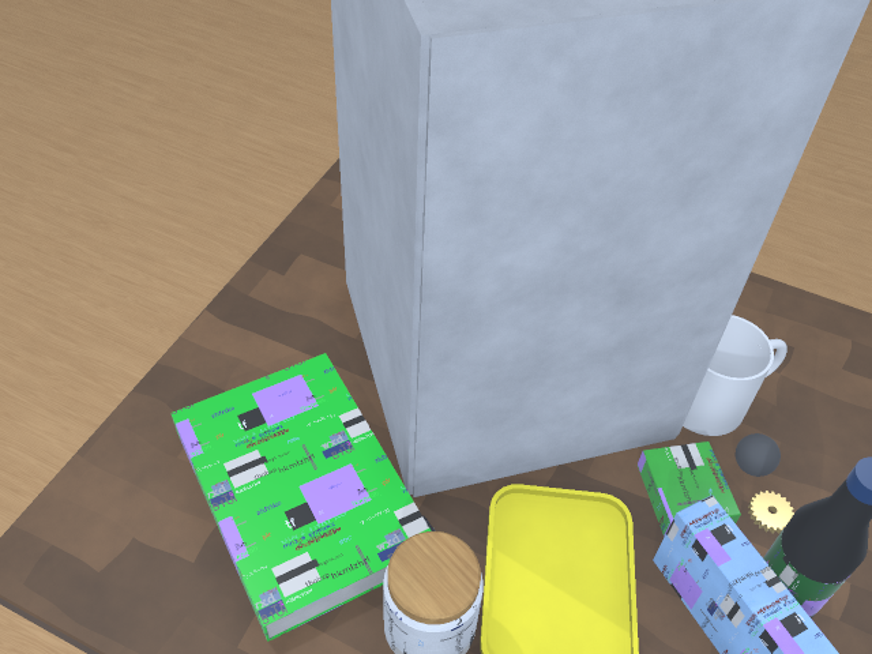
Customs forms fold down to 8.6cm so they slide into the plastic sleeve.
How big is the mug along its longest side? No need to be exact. about 12cm
